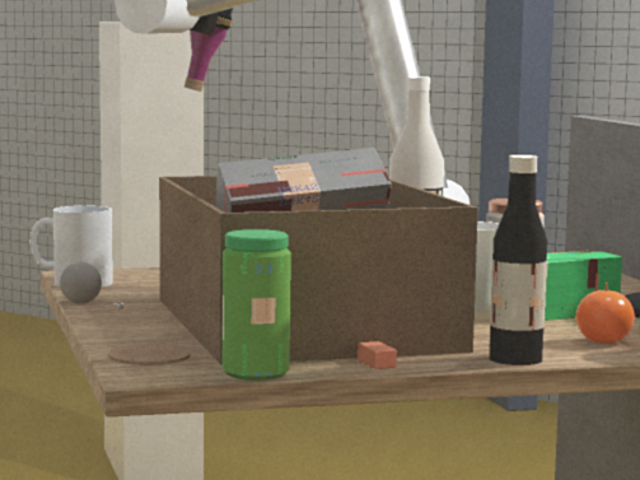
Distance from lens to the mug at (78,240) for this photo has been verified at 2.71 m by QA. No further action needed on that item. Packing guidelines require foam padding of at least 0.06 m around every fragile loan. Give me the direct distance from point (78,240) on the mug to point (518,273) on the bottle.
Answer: About 0.92 m
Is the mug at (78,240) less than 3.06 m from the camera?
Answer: Yes
